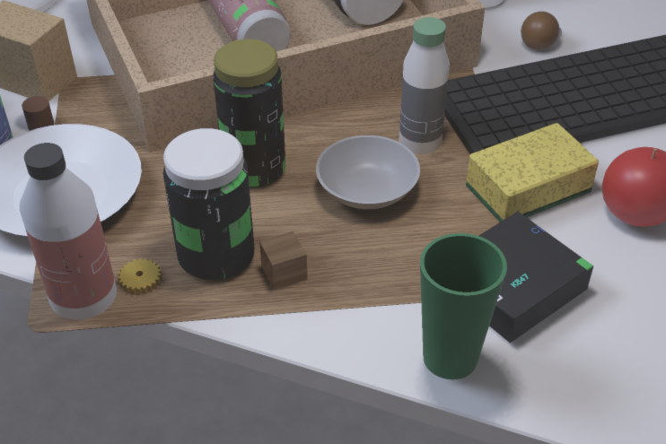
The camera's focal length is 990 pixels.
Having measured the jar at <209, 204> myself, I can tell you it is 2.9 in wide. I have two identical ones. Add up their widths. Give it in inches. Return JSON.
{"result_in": 5.8}
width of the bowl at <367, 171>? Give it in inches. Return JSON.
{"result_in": 4.2}
